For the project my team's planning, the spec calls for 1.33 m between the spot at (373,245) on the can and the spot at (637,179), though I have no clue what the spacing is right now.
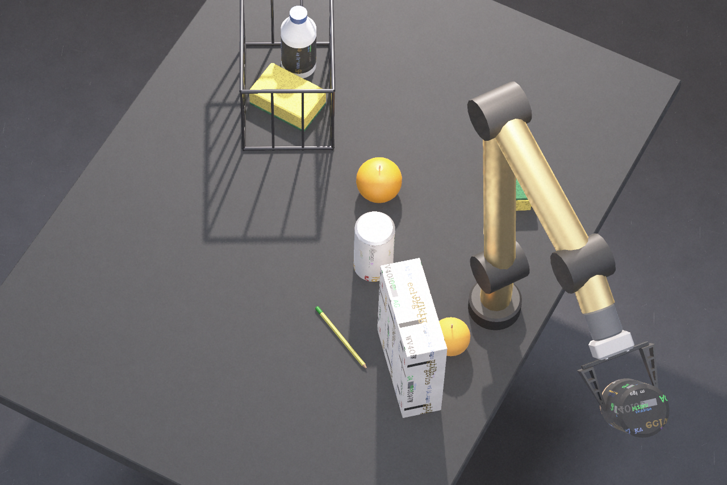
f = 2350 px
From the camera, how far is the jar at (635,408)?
Approximately 3.43 m
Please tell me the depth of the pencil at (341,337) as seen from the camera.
Approximately 3.85 m
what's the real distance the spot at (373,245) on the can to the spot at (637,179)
Approximately 1.13 m
